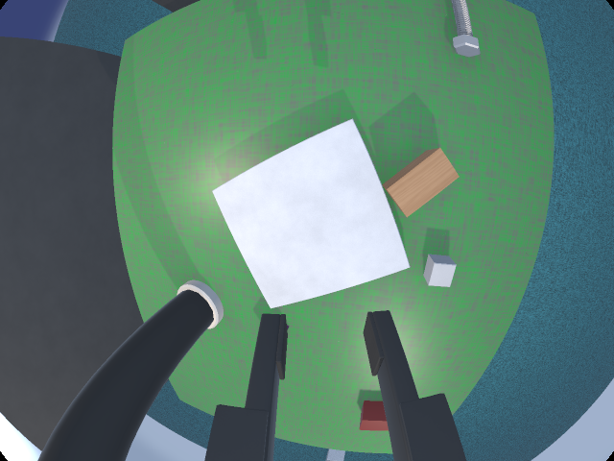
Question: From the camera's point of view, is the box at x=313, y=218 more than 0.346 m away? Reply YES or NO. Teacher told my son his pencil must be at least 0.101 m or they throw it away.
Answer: NO

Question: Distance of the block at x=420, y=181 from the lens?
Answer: 0.197 m

